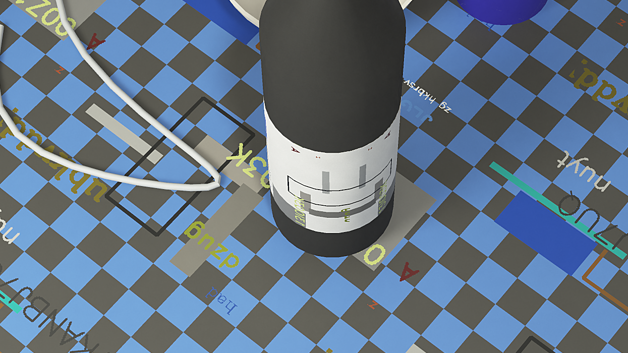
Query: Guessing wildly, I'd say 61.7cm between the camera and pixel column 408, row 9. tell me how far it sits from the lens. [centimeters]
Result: 129cm
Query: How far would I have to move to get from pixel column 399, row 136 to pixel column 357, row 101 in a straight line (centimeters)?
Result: 23.7cm
